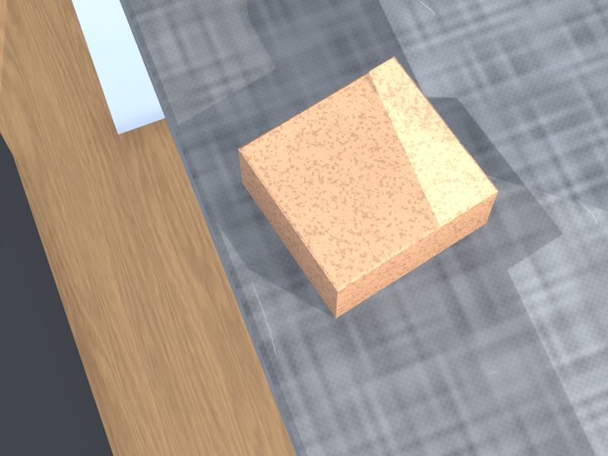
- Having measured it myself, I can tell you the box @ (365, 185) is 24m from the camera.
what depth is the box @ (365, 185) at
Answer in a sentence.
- It looks closer to 0.404m, so I'd double-check that 24m.
